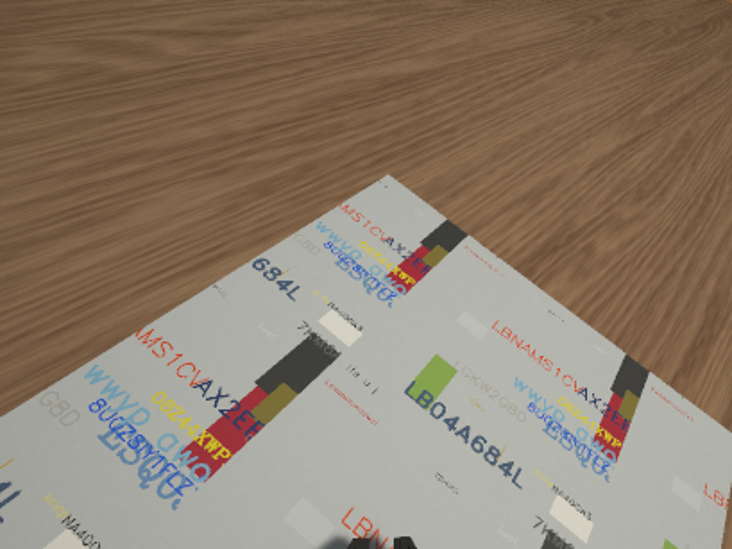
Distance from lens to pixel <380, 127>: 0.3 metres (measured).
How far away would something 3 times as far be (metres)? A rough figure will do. That comes to 0.9 metres.
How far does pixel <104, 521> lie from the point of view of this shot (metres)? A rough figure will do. It's 0.14 metres away.
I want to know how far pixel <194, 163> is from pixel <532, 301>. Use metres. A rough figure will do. 0.16 metres
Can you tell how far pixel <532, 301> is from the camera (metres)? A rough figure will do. The depth is 0.24 metres.
